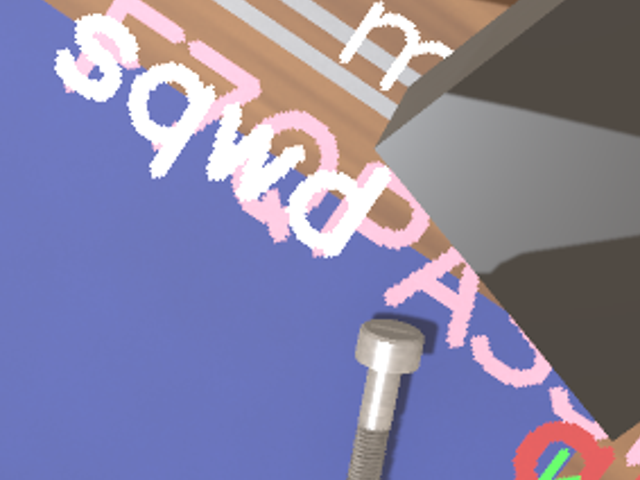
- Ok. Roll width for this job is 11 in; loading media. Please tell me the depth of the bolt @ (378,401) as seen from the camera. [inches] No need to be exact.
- Approximately 10 in
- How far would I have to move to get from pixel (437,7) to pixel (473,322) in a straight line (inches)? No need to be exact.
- Approximately 2 in
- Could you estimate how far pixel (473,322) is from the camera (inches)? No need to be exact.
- Approximately 10 in
